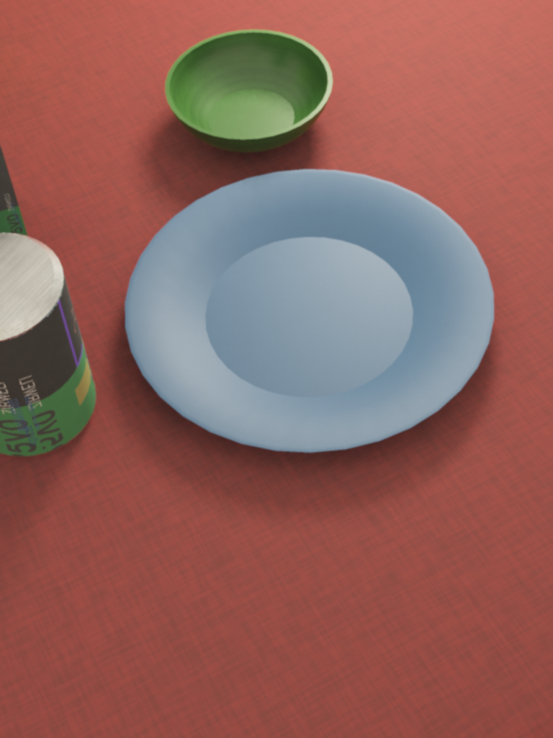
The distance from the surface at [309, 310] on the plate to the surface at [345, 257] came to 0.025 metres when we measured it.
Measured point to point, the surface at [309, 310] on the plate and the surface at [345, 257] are 0.025 metres apart.
